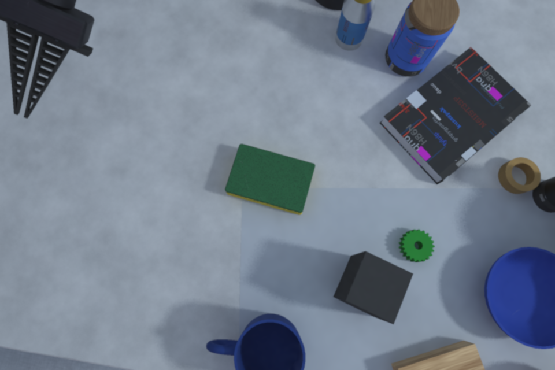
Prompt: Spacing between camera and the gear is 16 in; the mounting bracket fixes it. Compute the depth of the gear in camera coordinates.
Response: 16 in

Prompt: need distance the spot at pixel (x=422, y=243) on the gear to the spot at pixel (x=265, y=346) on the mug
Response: About 7.6 in

